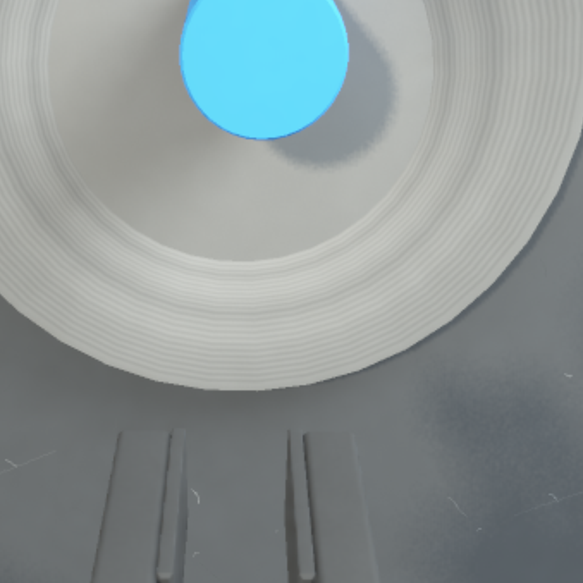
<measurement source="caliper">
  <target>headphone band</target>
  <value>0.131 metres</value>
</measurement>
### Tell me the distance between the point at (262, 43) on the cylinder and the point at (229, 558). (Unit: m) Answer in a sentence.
Going straight from the point at (262, 43) on the cylinder to the point at (229, 558) covers 0.232 metres.

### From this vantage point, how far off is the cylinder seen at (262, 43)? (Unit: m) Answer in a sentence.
The depth at the cylinder seen at (262, 43) is 0.245 metres.

